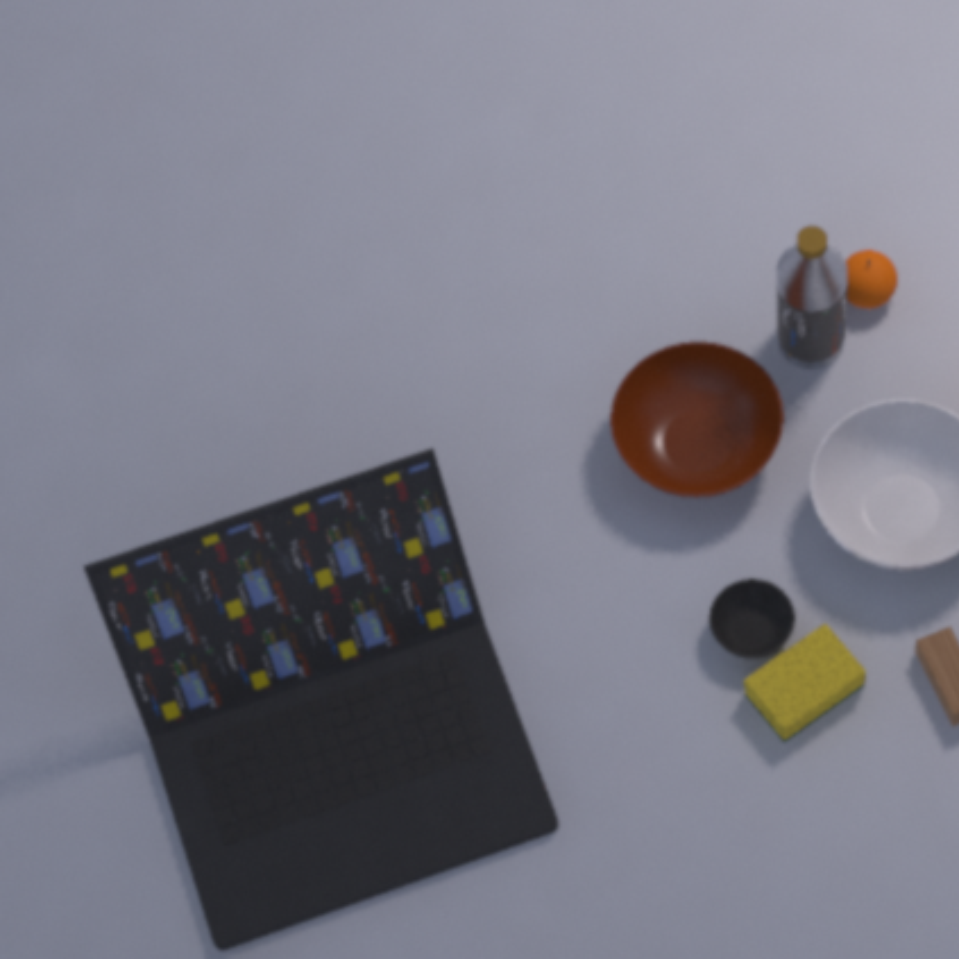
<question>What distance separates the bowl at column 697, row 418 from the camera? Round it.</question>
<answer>About 3.2 metres.</answer>
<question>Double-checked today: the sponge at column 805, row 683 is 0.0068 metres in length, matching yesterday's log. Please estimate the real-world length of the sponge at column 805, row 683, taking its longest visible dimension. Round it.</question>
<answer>I think there's been a mix-up: it looks like 0.1 metres, not 0.0068 metres.</answer>
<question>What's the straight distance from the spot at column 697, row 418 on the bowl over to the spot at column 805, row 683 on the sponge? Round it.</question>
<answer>About 0.3 metres.</answer>
